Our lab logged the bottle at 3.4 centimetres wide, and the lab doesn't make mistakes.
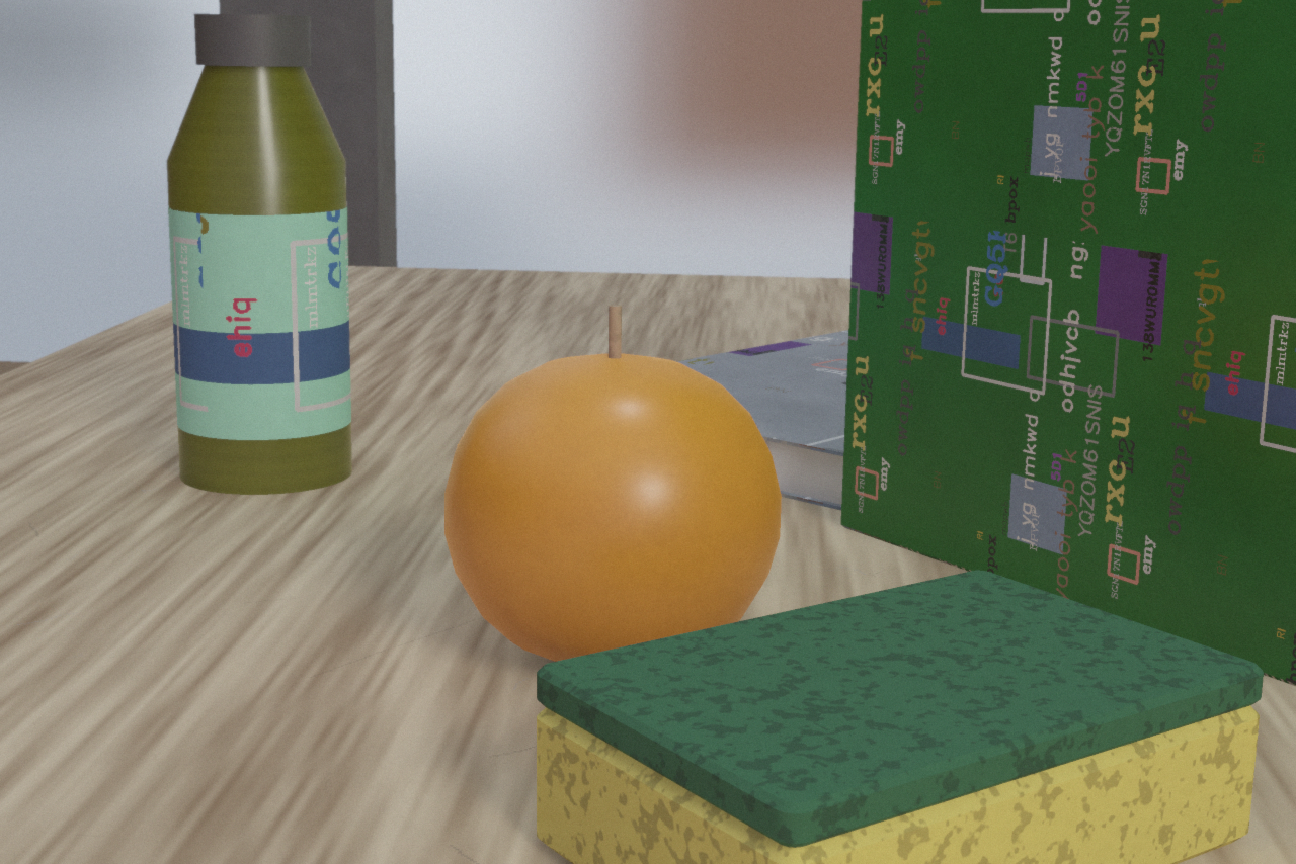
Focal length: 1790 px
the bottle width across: 3.4 centimetres.
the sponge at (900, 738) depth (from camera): 17.9 centimetres.
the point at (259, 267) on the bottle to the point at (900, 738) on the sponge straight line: 20.1 centimetres.
